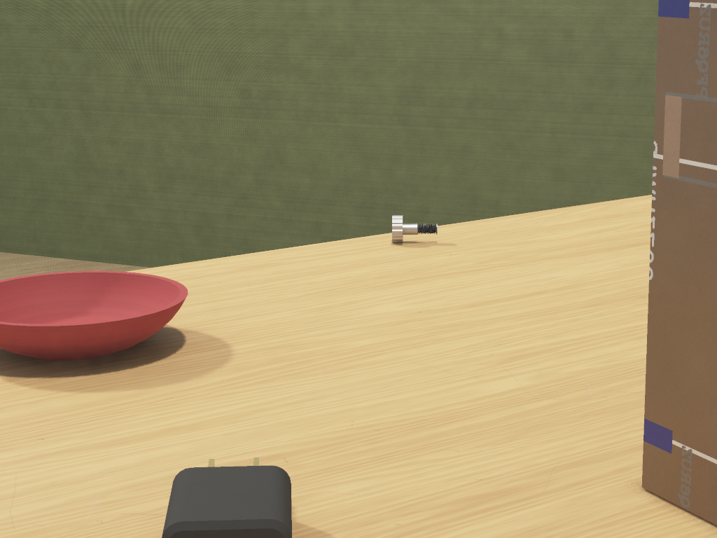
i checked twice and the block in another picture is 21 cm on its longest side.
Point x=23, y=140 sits 494.3 cm from the camera.
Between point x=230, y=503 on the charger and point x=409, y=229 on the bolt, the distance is 40.3 cm.
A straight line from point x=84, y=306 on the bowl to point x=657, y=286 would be 28.2 cm long.
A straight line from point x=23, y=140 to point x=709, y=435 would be 473.6 cm long.
